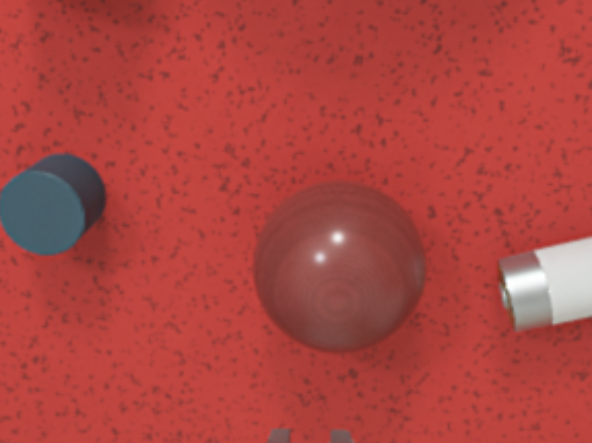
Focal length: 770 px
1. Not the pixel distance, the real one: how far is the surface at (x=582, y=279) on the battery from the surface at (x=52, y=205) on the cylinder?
about 175 mm
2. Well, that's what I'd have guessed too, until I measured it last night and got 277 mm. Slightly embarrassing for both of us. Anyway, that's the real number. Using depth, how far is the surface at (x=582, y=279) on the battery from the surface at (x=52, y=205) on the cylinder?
277 mm
